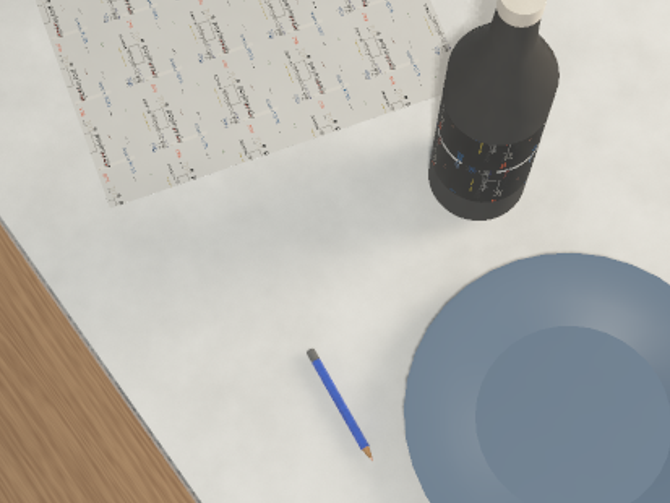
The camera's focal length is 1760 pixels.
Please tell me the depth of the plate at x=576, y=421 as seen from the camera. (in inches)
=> 51.1
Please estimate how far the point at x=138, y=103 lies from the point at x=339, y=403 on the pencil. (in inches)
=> 11.4
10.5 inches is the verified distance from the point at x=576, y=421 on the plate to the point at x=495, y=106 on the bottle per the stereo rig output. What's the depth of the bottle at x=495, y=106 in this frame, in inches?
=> 45.8
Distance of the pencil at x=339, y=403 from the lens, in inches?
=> 50.9
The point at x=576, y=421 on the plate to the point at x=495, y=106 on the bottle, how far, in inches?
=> 10.5
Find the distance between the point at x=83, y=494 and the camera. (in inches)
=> 78.5
